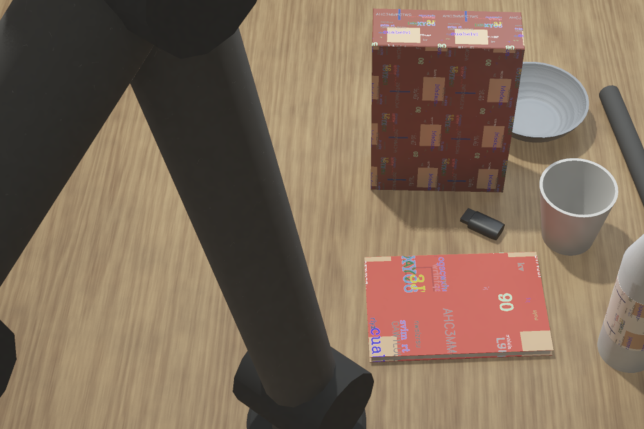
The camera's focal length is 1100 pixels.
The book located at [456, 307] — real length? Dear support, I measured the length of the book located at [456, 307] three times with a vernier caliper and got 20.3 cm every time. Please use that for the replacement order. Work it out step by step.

True span = 20.3 cm (from the question)
Answer: 20.3 cm
